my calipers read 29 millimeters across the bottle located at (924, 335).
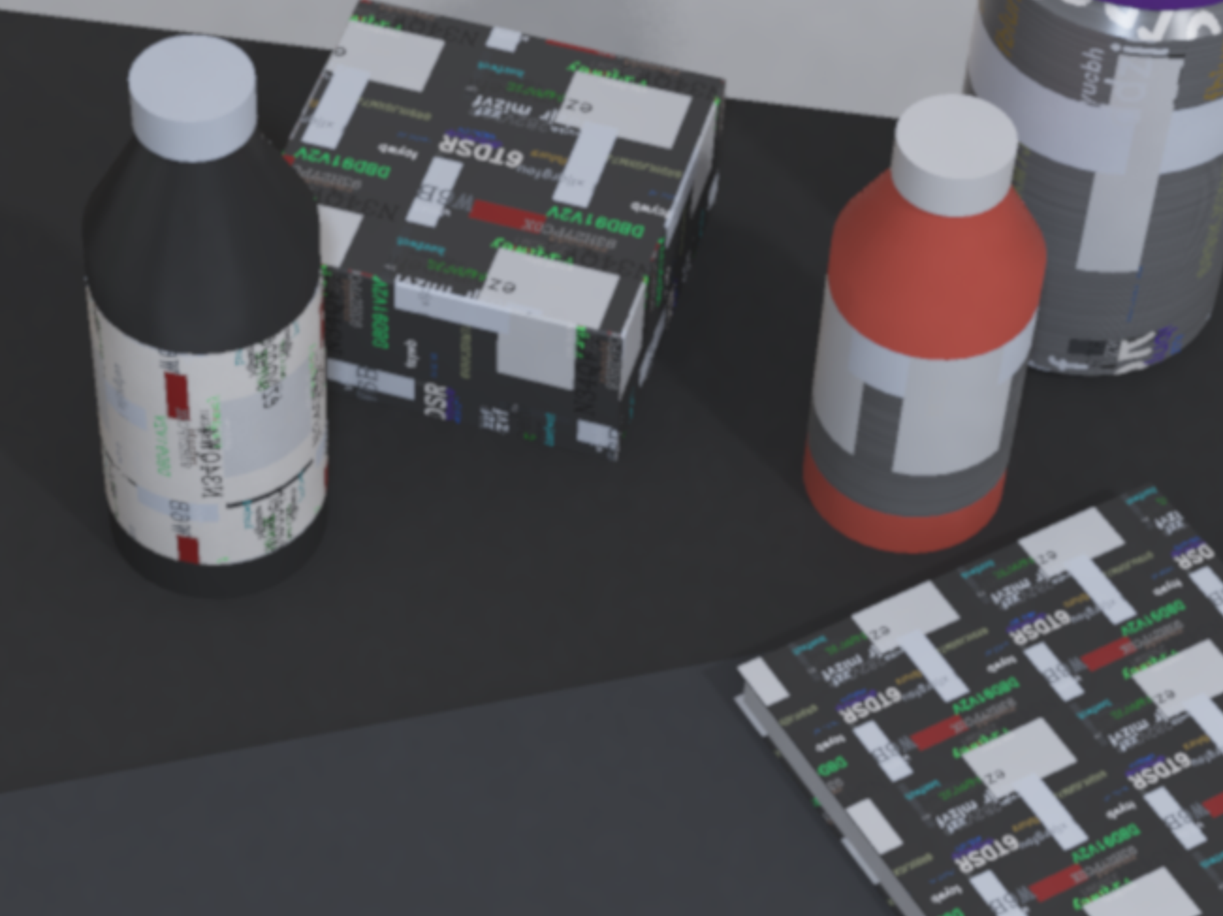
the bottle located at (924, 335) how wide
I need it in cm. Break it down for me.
Real size ~ 2.9 cm (given)
No estimate is needed, so the answer is 2.9 cm.
